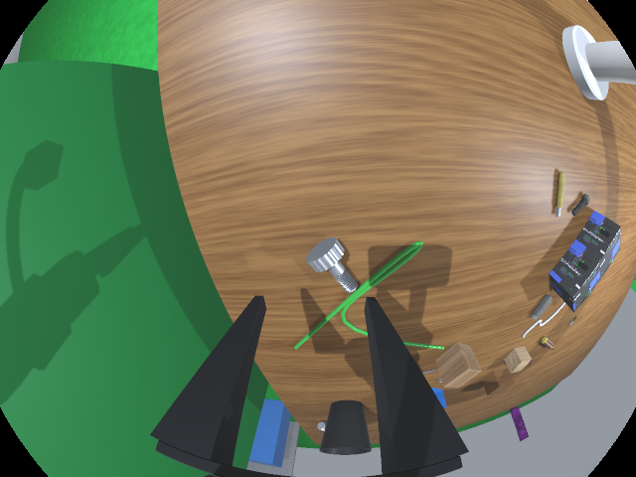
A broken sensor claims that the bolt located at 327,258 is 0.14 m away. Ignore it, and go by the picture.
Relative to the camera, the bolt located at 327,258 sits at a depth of 0.16 m.
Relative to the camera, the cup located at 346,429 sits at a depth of 0.259 m.
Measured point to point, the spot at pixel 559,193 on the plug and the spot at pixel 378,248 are 0.213 m apart.
